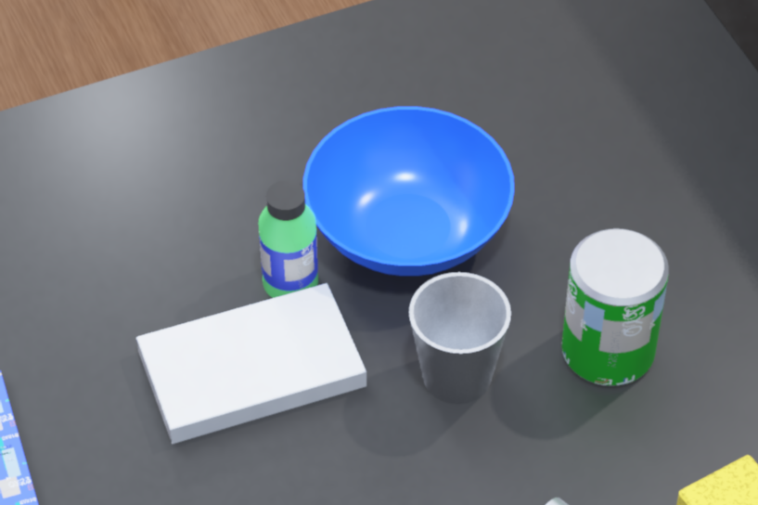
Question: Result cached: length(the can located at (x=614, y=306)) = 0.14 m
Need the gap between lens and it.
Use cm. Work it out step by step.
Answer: Real size ≈ 14.0 cm (given)
Endpoints: (600, 384), (625, 230)
Apparent size = √((625 − 600)² + (384 − 230)²) = 156 px
Focal length ≈ 2130 px
Distance = focal length × real size ÷ apparent size = 2130 × 14.0 ÷ 156 = 191.2 cm
